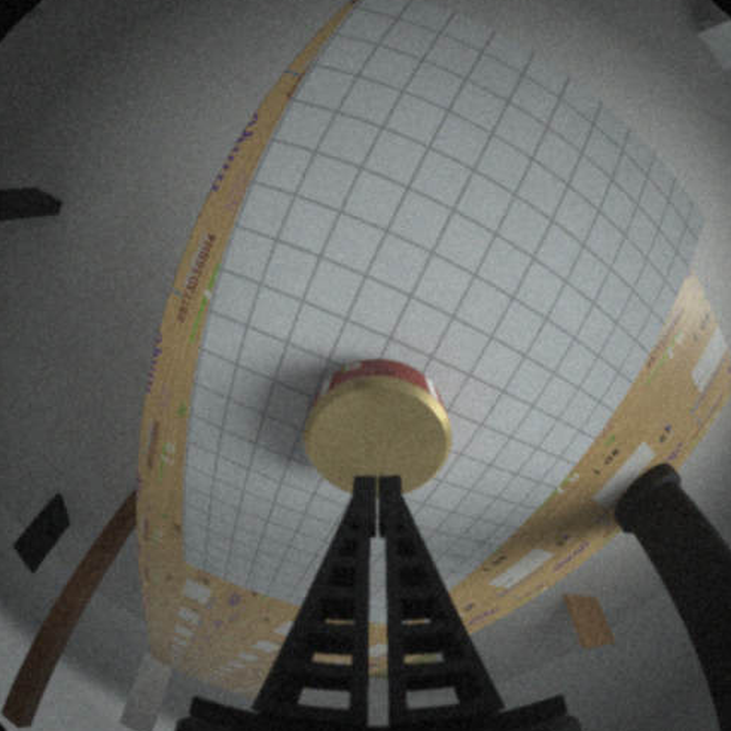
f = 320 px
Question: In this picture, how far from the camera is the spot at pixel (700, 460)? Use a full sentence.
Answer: The spot at pixel (700, 460) sits 42 inches from the camera.

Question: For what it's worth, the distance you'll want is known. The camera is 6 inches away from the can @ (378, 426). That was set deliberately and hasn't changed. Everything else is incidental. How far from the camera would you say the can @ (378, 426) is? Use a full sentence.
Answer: Relative to the camera, the can @ (378, 426) sits at a depth of 6 inches.

